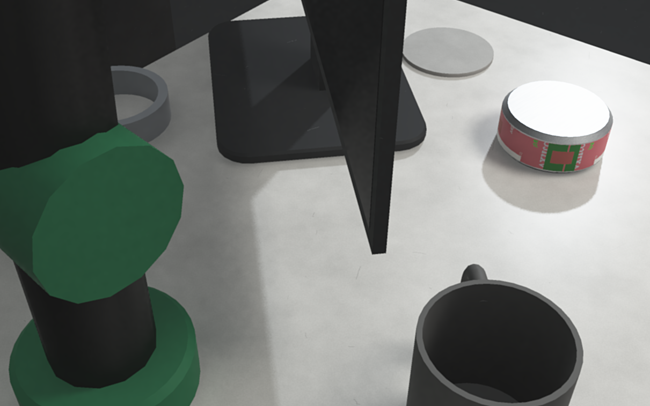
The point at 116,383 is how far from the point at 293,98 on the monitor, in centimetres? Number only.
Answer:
32.3
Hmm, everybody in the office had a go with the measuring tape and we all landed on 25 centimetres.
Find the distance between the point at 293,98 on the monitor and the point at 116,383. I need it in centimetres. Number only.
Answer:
25
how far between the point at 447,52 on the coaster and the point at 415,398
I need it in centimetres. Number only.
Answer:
33.3
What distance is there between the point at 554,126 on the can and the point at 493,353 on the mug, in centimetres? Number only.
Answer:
17.7
